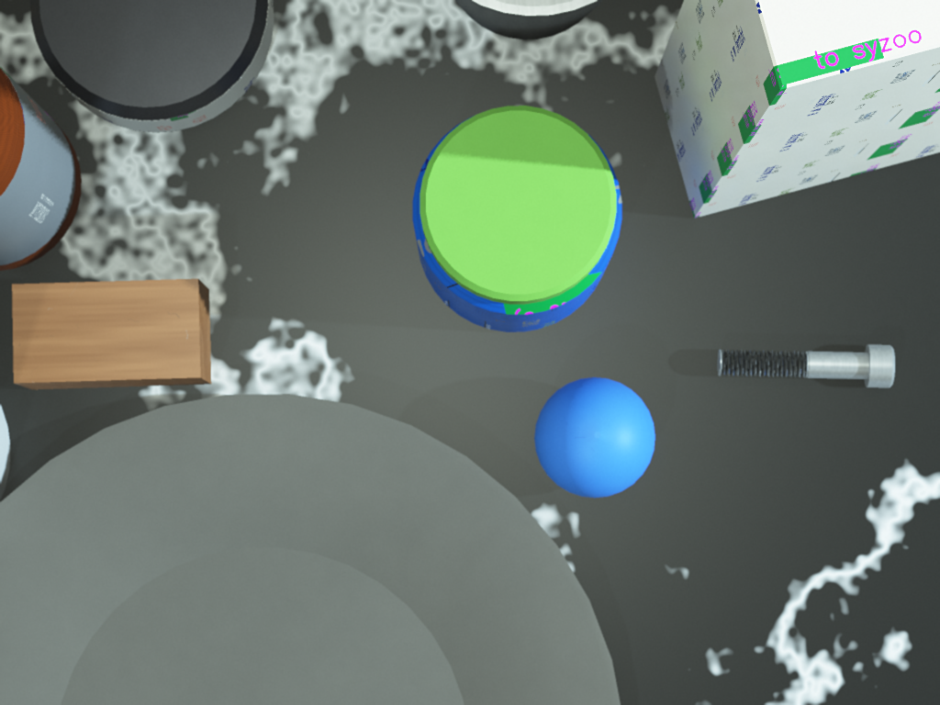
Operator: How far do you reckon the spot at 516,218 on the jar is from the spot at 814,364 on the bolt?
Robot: 14.4 cm.
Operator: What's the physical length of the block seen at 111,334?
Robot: 6.9 cm.
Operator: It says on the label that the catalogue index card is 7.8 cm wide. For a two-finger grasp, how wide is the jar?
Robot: 7.1 cm.
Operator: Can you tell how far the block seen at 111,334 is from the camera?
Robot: 89.7 cm.
